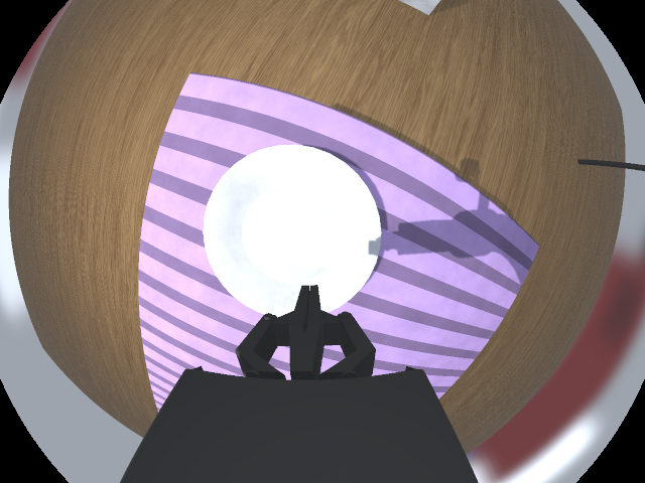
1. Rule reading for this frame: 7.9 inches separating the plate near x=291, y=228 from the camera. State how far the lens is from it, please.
You said it's 7.9 inches.
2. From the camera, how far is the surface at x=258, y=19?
That's 18.3 inches.
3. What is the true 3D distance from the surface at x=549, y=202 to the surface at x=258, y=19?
It comes to 60.8 inches.
